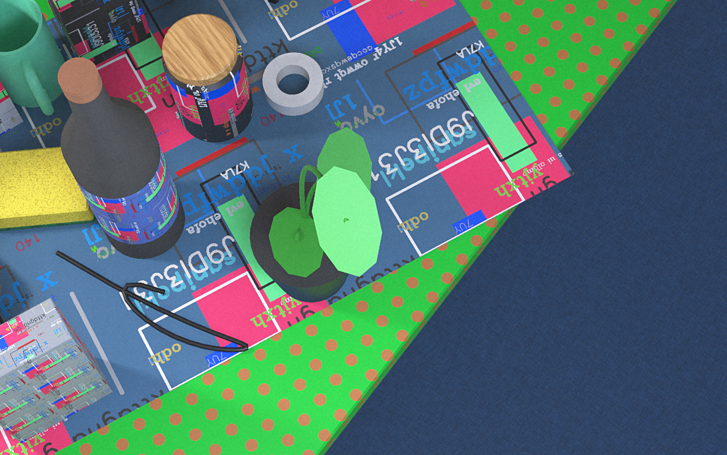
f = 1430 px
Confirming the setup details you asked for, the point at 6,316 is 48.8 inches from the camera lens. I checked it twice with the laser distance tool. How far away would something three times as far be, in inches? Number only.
146.4
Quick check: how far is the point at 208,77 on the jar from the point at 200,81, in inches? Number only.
0.3
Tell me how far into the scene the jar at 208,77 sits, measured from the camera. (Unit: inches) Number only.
46.3
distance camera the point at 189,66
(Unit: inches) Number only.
46.4
